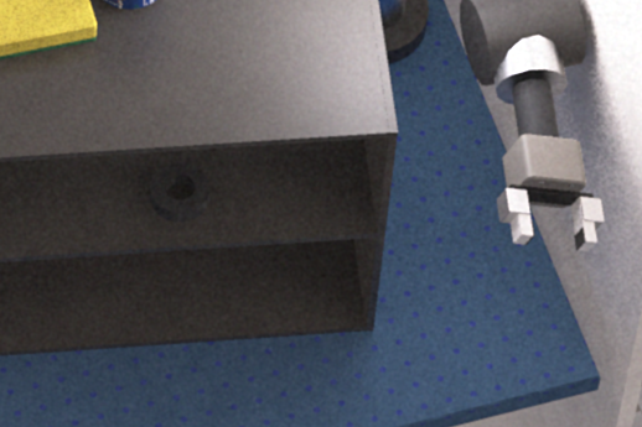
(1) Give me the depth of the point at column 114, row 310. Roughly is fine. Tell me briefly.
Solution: Maybe 4.7 metres.
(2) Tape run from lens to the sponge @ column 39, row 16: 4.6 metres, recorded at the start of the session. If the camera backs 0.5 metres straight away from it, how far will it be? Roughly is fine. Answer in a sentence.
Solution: That would be 5.1 metres.
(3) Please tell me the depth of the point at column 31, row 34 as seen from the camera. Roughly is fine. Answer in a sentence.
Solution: The depth is 4.6 metres.
